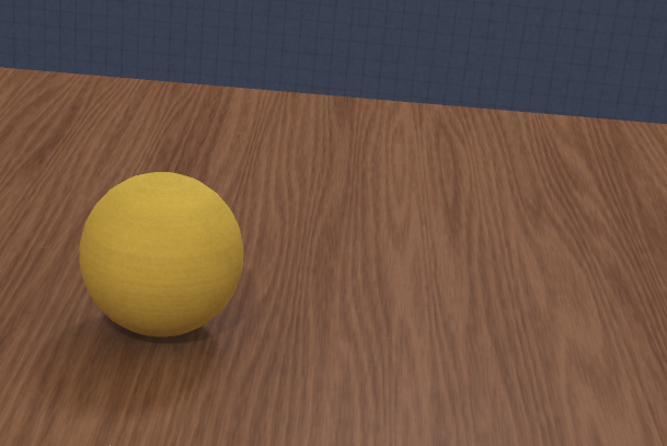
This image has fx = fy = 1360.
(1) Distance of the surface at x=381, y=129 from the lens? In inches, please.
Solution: 21.2
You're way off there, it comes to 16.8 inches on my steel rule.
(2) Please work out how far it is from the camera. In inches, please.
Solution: 16.8
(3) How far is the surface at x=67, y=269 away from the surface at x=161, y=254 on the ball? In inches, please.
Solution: 2.2
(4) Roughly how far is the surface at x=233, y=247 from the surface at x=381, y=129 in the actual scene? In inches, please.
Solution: 6.4
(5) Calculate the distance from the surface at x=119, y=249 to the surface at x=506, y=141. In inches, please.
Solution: 7.5
